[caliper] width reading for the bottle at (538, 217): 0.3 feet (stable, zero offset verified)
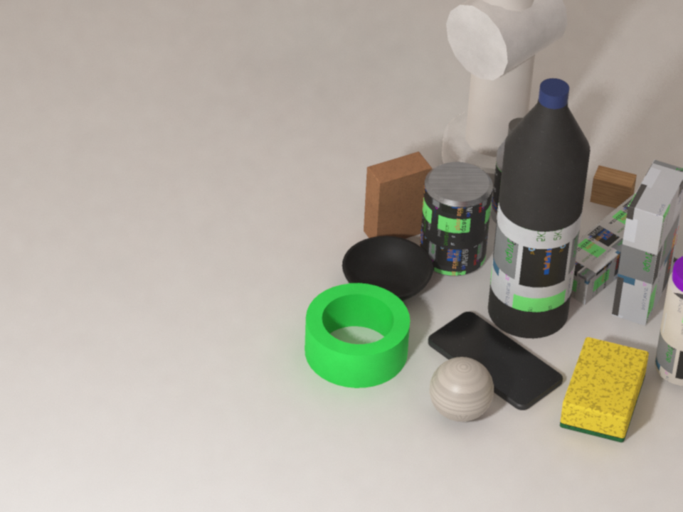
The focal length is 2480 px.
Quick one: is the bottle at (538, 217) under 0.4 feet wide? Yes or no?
Yes.

